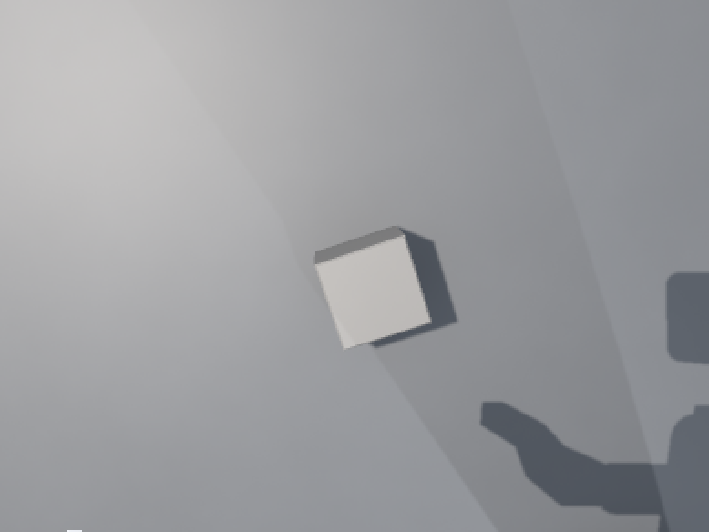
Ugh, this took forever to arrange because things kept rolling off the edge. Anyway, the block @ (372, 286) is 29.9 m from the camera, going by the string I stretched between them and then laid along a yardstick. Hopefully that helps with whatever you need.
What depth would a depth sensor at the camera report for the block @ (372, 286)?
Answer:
I think there's been a mix-up: it looks like 29.9 centimeters, not 29.9 m.
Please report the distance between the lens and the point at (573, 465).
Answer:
36.5 centimeters
